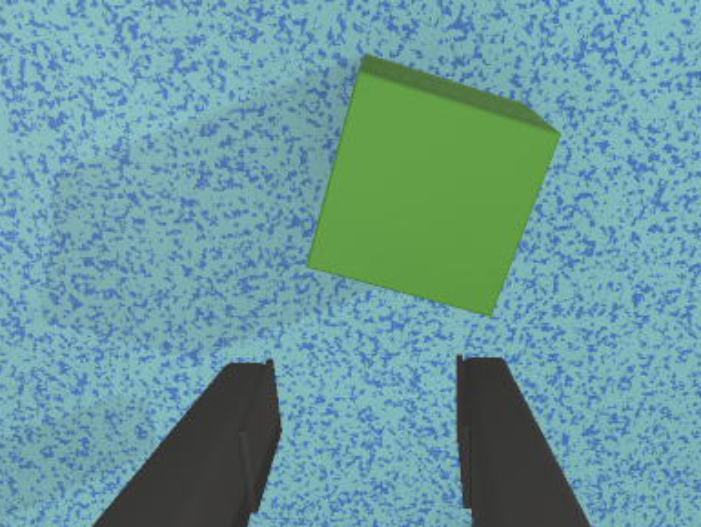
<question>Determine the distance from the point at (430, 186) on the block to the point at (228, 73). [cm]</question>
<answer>Approx. 5.1 centimeters</answer>
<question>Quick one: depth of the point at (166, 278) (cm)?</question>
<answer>Approx. 15.3 centimeters</answer>
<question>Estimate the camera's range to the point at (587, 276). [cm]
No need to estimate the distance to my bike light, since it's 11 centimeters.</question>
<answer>Approx. 14.7 centimeters</answer>
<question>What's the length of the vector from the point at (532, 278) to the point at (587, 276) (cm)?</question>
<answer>Approx. 1.2 centimeters</answer>
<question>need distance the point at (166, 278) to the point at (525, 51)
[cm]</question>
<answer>Approx. 8.7 centimeters</answer>
